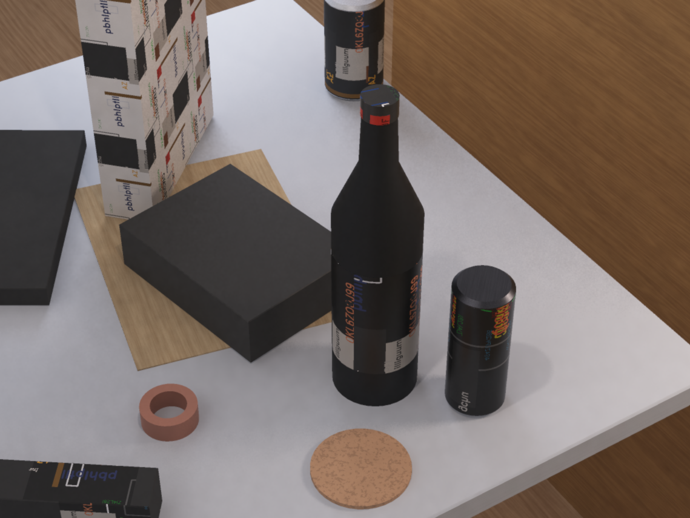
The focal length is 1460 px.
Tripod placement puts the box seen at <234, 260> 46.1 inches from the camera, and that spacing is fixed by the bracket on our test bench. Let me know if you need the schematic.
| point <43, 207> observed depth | 49.8 inches |
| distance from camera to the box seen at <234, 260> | 46.1 inches |
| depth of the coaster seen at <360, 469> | 41.7 inches |
